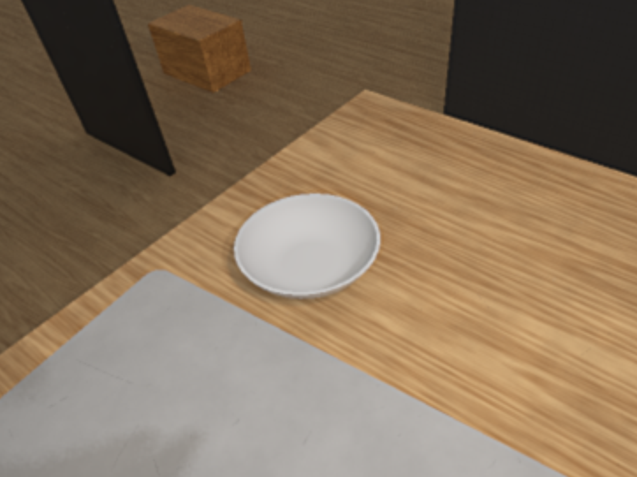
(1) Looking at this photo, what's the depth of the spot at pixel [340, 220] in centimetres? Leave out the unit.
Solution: 53
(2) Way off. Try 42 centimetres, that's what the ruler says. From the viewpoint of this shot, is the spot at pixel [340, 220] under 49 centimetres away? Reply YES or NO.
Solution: YES
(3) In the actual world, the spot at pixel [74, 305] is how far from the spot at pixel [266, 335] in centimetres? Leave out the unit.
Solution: 15
